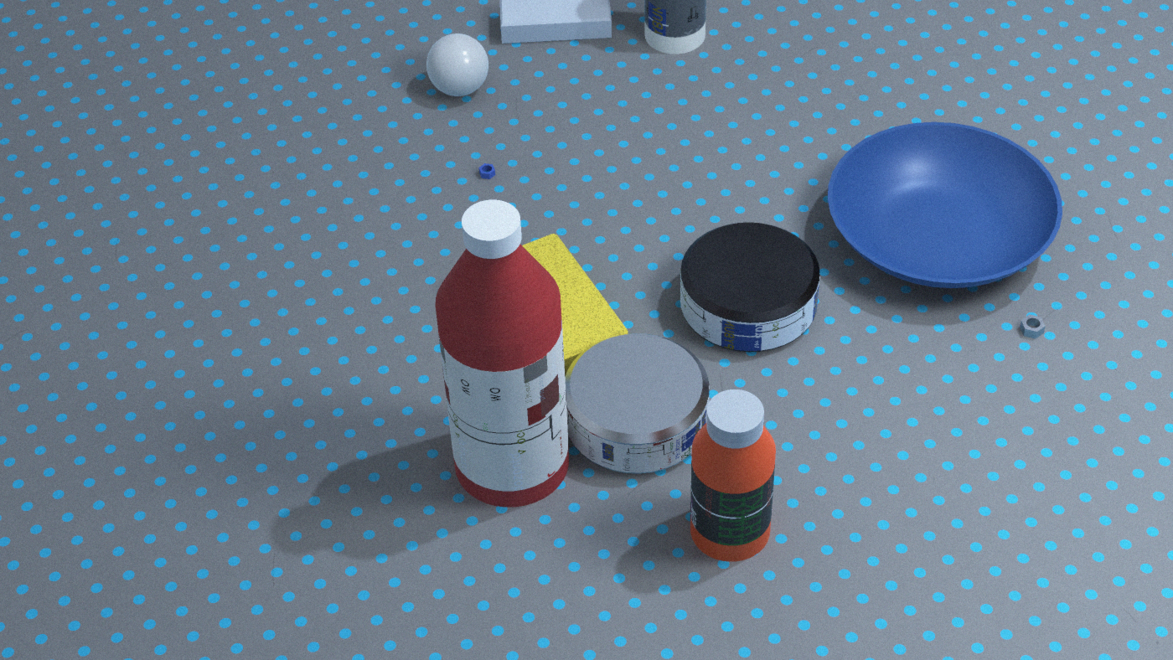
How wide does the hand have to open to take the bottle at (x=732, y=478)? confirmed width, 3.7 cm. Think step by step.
Real size ≈ 3.7 cm (as stated)
No estimate is needed, so the answer is 3.7 cm.
